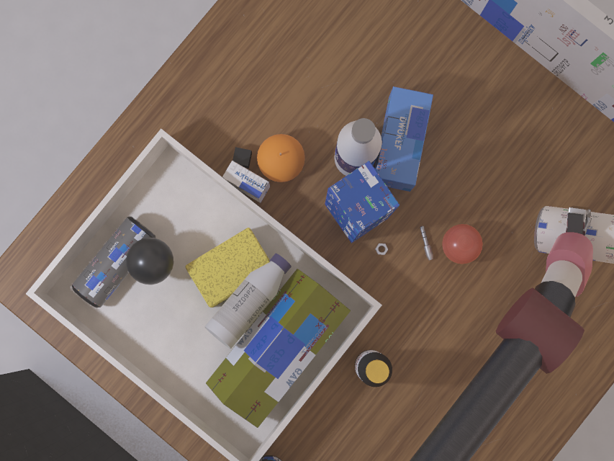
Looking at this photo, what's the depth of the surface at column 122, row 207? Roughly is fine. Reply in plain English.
Roughly 1.5 metres from the viewpoint.
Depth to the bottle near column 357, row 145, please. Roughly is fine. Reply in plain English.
It's roughly 1.3 metres from the lens.
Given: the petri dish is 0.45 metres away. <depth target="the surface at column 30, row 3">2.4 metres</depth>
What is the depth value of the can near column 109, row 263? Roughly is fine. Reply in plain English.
1.4 metres.
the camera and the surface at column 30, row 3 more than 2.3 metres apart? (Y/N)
Y
